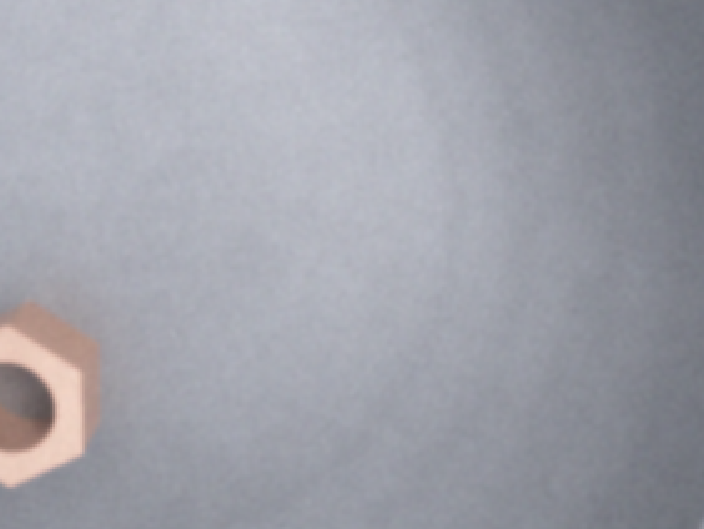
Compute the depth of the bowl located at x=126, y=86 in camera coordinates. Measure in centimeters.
16.2 cm

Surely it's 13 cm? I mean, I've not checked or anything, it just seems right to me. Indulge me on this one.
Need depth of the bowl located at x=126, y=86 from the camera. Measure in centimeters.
16.2 cm

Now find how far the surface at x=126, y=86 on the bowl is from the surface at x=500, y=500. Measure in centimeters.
6.9 cm

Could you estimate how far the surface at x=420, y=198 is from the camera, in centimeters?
16.5 cm

